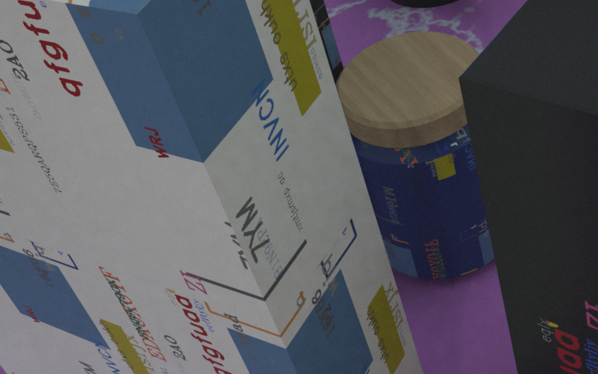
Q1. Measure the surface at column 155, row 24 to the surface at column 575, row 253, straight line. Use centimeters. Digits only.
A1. 15.5

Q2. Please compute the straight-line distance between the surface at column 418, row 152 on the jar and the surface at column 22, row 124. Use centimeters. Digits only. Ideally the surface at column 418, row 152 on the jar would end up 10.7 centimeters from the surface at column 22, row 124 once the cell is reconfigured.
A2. 20.3

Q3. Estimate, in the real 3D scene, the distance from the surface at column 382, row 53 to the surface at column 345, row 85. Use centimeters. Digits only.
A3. 2.5

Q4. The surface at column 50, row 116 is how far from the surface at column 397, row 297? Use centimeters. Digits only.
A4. 13.5

